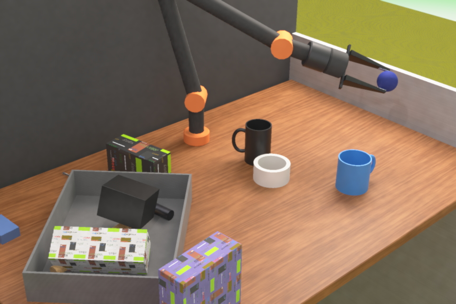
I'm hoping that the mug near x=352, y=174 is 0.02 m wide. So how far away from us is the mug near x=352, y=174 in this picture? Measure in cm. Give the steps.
True span ≈ 8.3 cm
Opposite edges: (336, 170), (369, 174)
Span in pixels = √((369 - 336)² + (174 - 170)²) = 33 px
Focal length ≈ 680 px
Distance = focal length · true span / span in pixels = 680 · 8.3 / 33 = 171.0 cm
